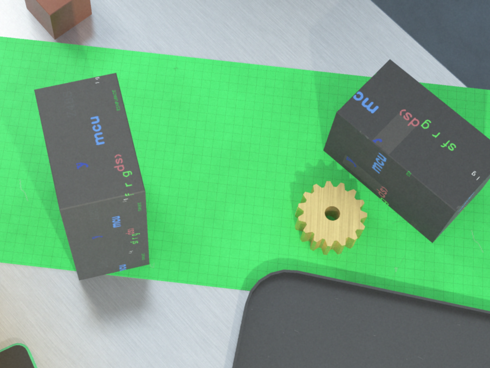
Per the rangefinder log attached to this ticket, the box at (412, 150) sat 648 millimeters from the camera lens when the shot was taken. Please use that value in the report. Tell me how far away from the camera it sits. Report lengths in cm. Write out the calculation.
Distance from the camera ≈ 64.8 cm (given)
Answer: 64.8 cm
